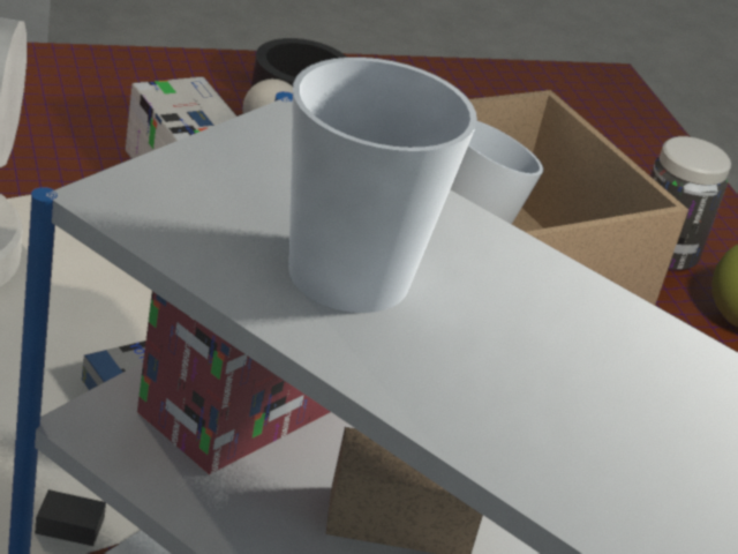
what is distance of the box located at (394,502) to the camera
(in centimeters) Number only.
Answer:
79.4
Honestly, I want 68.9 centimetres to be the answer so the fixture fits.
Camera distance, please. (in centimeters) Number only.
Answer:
79.4
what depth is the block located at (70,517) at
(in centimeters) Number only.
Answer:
99.1
